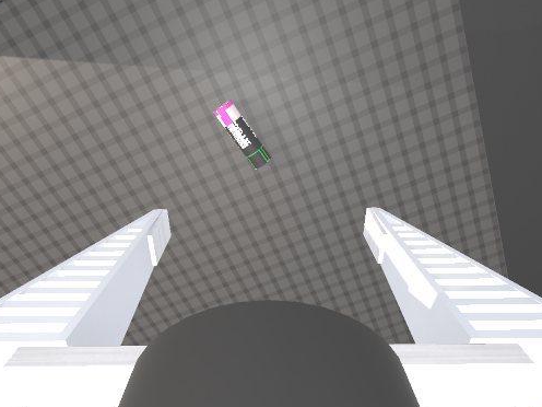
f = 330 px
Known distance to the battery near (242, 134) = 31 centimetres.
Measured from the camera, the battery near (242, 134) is 31 centimetres away.
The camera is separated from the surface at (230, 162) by 34.3 centimetres.
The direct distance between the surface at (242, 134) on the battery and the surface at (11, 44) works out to 22.4 centimetres.
